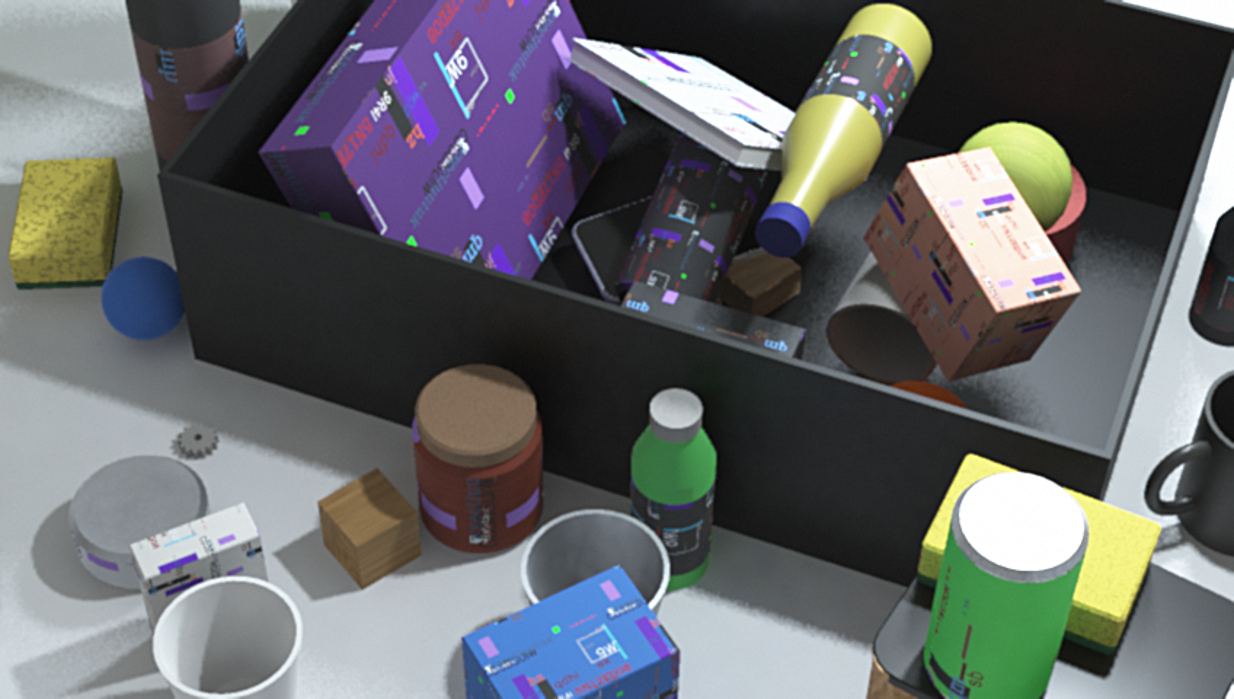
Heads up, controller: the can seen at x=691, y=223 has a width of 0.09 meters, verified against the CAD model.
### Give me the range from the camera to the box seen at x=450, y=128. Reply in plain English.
1.9 meters from the camera.

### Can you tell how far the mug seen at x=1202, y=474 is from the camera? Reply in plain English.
1.8 meters from the camera.

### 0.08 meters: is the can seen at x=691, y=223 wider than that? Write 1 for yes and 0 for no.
1

